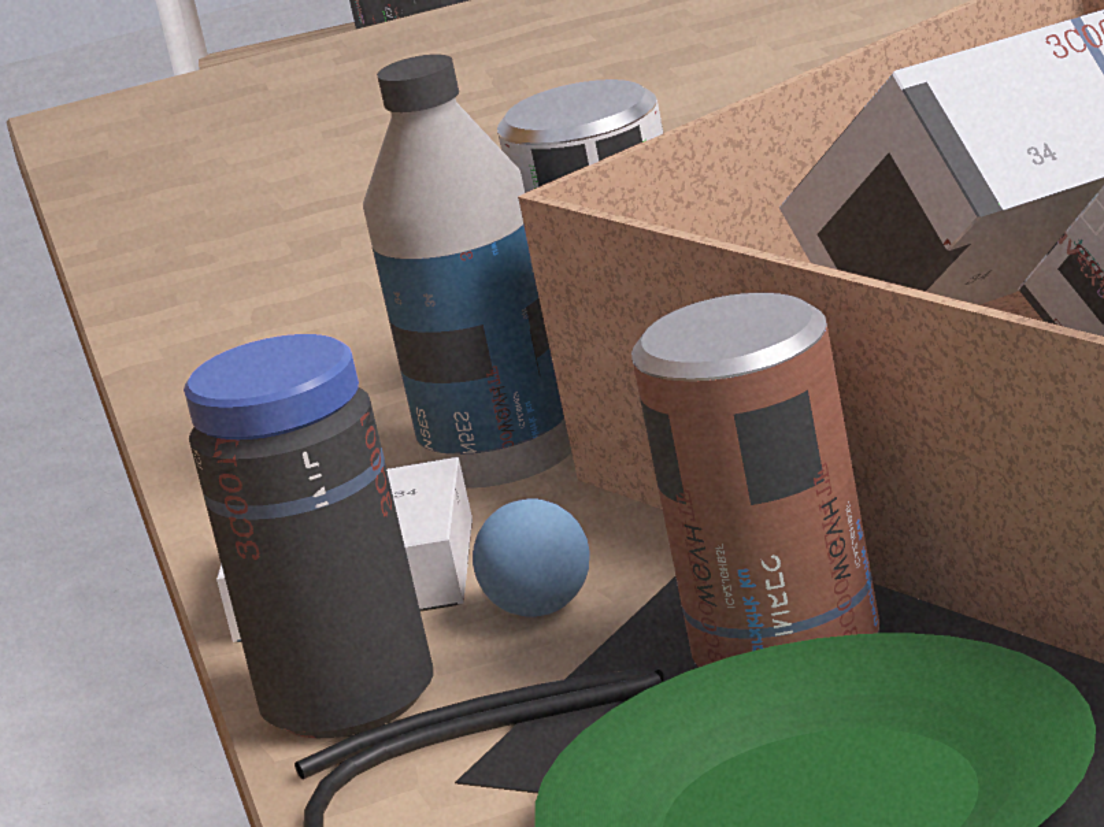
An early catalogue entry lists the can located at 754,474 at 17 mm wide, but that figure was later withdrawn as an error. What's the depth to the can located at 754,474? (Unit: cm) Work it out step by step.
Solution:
Actual span ≈ 6.5 cm
Endpoints: (659, 492), (850, 455)
Apparent span = √((850 − 659)² + (492 − 455)²) = 195 px
Focal length ≈ 3590 px
Depth = focal length × actual span / apparent span = 3590 × 6.5 / 195 = 119.7 cm
